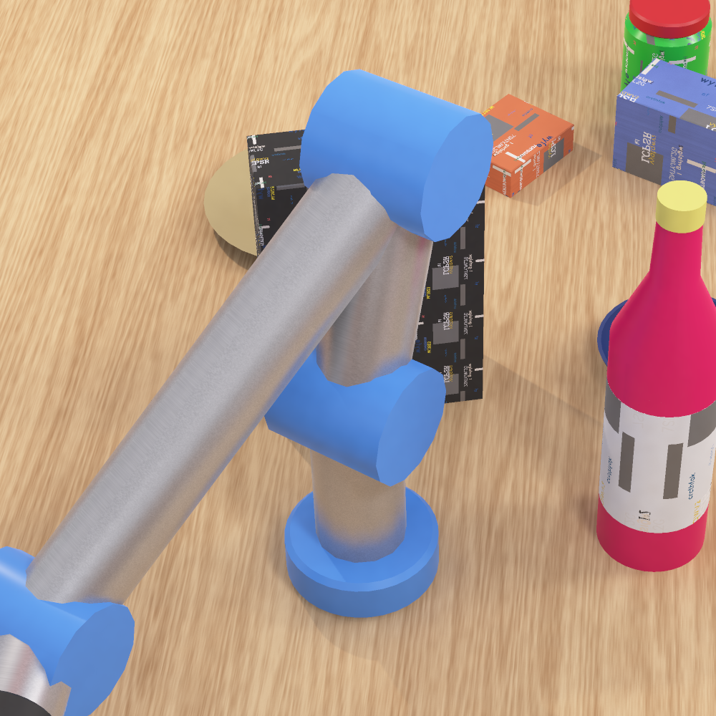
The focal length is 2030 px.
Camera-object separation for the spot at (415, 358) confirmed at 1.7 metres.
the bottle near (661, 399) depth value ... 1.47 metres
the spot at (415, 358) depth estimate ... 1.7 metres
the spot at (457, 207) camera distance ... 1.4 metres
